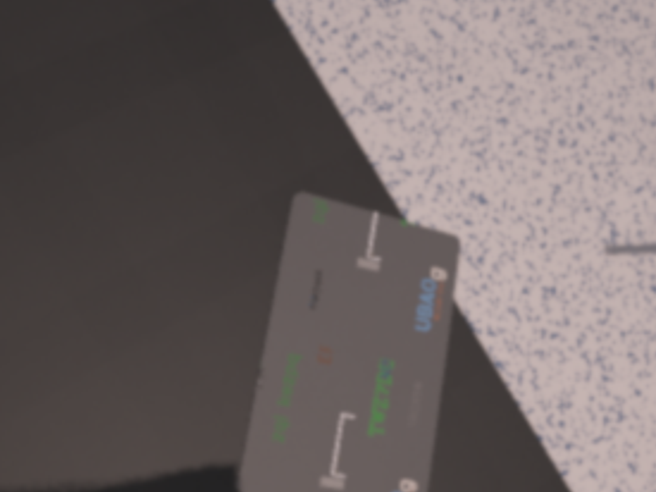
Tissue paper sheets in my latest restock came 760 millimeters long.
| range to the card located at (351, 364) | 260 millimeters. |
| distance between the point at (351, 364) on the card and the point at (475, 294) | 47 millimeters. |
